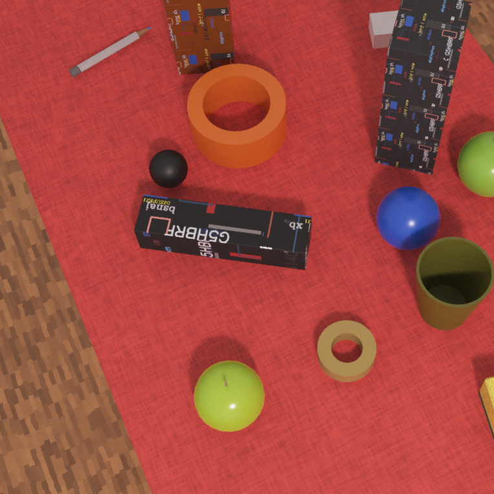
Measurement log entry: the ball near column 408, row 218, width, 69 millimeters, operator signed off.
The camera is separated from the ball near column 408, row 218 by 959 millimeters.
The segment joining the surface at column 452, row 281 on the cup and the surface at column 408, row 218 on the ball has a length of 89 millimeters.
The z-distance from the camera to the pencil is 1133 millimeters.
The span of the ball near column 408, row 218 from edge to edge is 69 millimeters.
